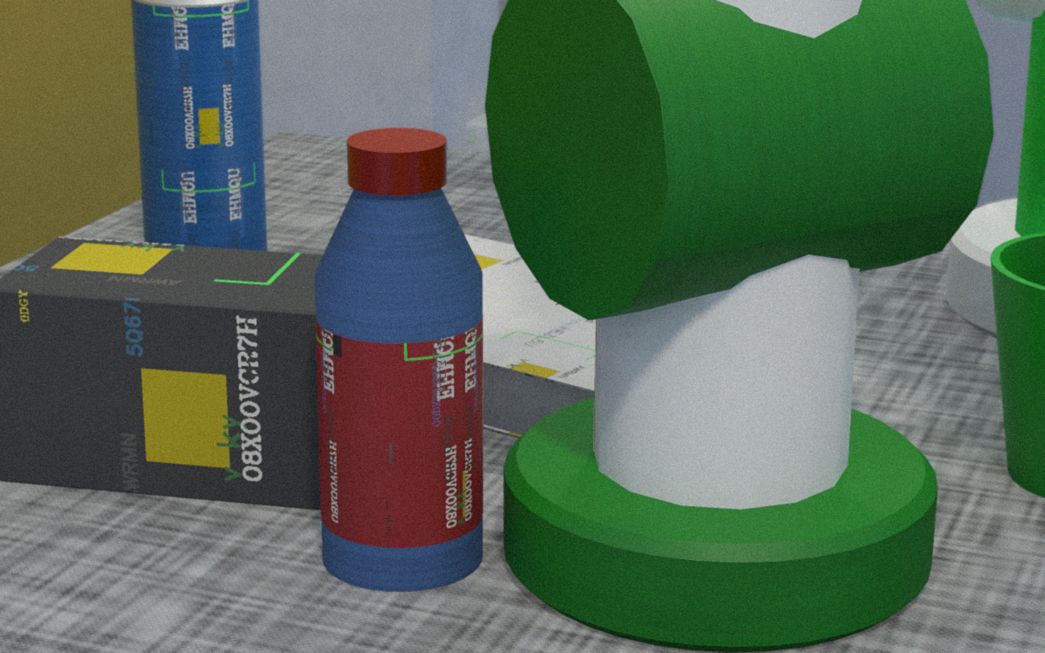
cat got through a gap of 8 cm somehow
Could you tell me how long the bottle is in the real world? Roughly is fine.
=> approximately 14 cm
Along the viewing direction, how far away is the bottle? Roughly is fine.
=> approximately 64 cm
